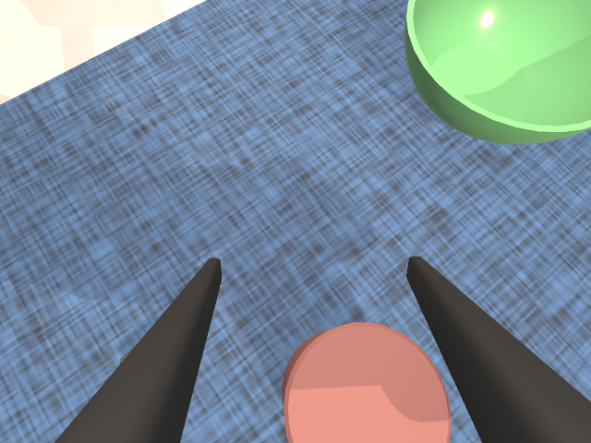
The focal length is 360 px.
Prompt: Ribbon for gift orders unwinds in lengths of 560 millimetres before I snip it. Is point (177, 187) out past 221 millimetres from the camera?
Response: No

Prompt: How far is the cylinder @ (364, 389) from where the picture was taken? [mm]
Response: About 108 millimetres

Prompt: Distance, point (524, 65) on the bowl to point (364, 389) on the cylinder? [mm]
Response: About 206 millimetres

